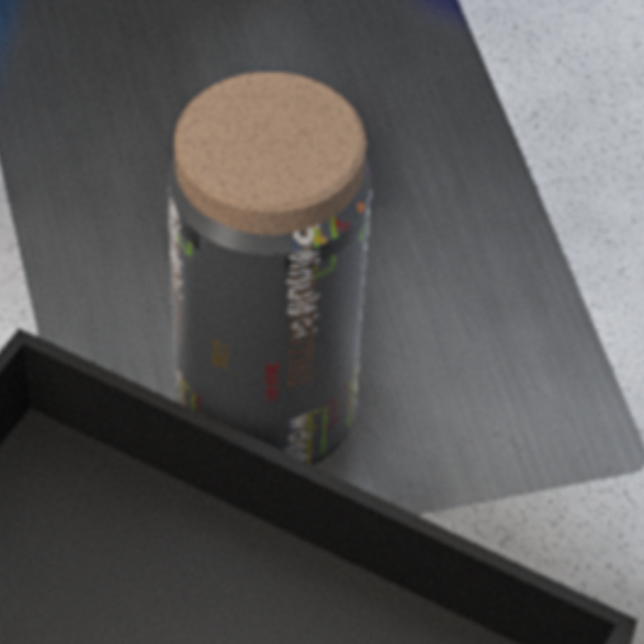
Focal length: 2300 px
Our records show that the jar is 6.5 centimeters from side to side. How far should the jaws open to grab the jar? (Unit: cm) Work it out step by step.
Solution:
True size: about 6.5 cm (from the question)
So the width is 6.5 cm.
